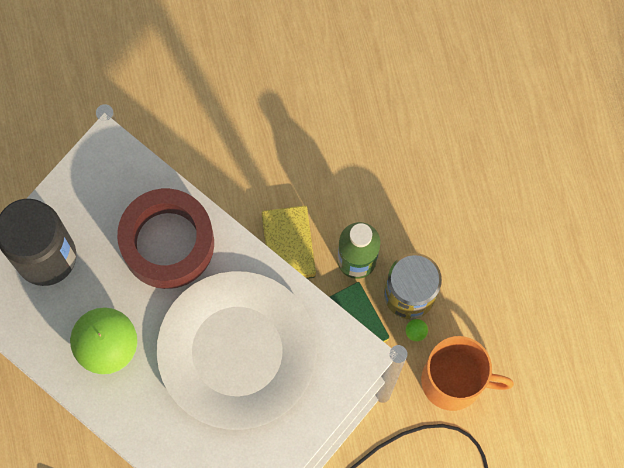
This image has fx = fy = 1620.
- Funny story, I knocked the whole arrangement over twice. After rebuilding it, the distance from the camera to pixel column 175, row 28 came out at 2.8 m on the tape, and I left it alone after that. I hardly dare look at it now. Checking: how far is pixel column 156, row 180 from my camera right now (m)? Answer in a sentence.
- Pixel column 156, row 180 sits 2.3 m from the camera.
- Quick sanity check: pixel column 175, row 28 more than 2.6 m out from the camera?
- yes
